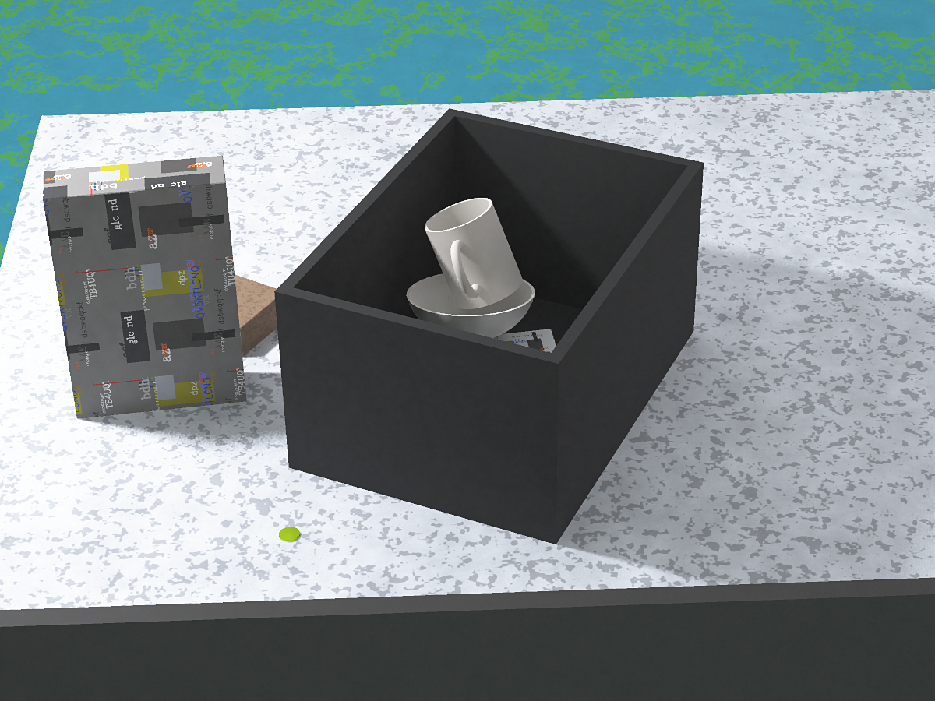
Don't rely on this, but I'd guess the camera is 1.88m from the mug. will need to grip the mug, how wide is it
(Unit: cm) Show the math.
Depth ≈ 217.9 cm
Edges: (440, 267), (506, 240)
Apparent span = sqrt((506 - 440)^2 + (267 - 240)^2) = 71 px
Focal length ≈ 2070 px
True span = depth * apparent span / focal length = 217.9 * 71 / 2070 = 7.5 cm
